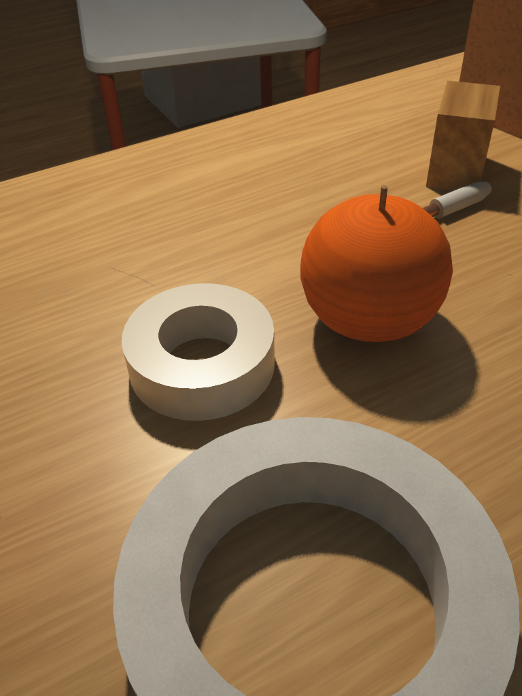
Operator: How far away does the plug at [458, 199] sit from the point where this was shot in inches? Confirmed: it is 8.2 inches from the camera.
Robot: 8.2
